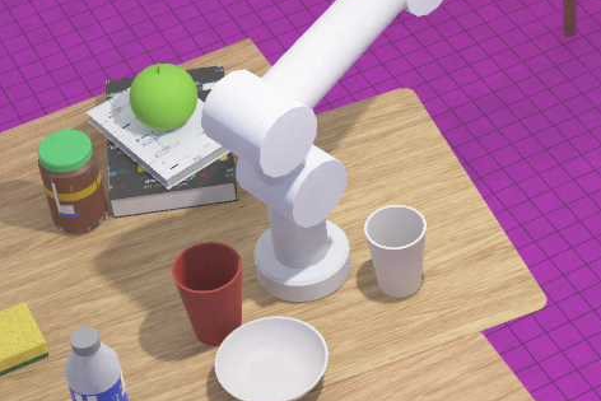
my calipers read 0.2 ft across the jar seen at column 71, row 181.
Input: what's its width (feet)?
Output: 0.2 ft.
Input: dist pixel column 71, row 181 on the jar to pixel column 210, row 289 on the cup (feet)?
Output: 0.7 ft.
